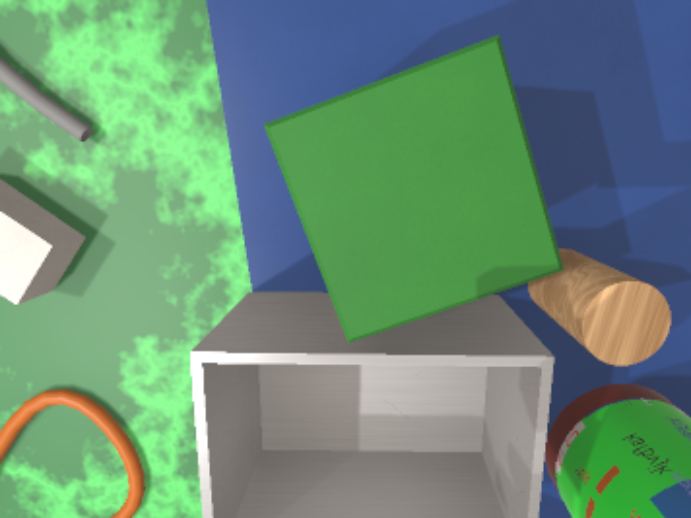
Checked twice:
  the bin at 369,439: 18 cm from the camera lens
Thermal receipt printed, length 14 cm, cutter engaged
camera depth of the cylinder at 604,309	12 cm
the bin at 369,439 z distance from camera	18 cm
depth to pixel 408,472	17 cm
